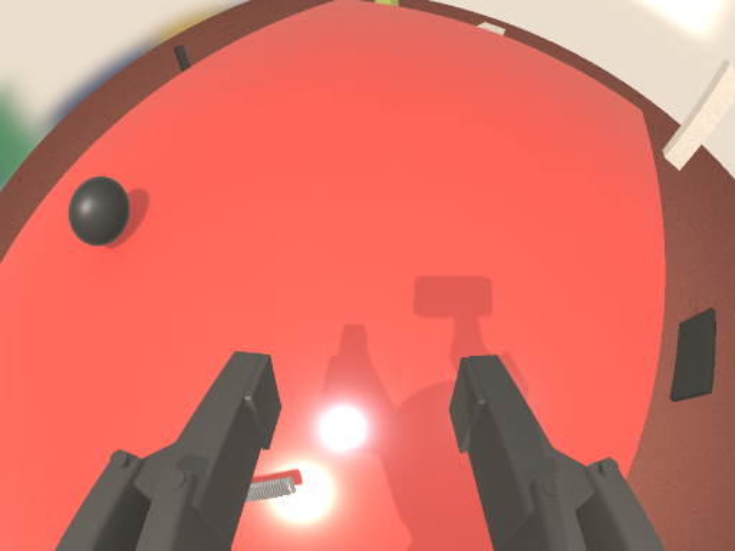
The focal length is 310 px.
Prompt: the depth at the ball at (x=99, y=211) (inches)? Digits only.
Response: 7.3

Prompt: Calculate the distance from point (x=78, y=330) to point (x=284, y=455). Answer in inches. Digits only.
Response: 8.9

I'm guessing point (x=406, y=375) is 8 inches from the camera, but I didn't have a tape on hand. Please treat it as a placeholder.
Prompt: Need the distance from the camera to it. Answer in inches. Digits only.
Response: 7.3

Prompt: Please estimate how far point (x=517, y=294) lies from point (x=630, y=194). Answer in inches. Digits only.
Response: 9.5

